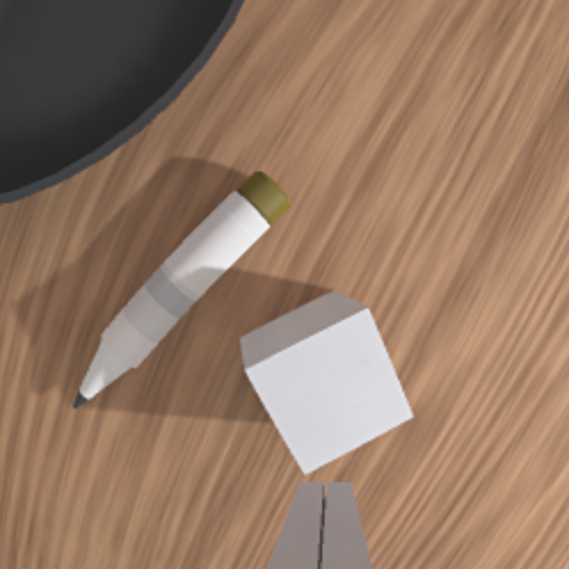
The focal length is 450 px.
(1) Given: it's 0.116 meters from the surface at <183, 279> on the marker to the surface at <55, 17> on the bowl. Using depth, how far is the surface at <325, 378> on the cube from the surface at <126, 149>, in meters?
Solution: 0.106 meters
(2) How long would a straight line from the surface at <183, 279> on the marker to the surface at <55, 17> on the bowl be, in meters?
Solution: 0.116 meters
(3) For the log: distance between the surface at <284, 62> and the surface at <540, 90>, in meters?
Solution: 0.114 meters
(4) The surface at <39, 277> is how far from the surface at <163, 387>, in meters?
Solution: 0.063 meters
